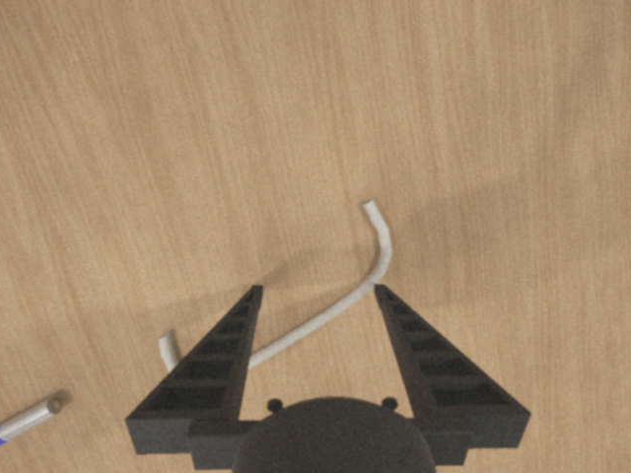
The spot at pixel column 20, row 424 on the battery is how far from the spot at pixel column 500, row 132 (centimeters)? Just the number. 32.1
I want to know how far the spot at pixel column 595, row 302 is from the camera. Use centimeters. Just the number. 22.9
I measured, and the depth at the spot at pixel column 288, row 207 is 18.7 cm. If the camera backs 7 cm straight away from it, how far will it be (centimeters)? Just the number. 25.7
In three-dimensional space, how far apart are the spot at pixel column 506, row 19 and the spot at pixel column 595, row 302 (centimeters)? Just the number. 19.4
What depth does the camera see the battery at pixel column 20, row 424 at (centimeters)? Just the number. 17.8
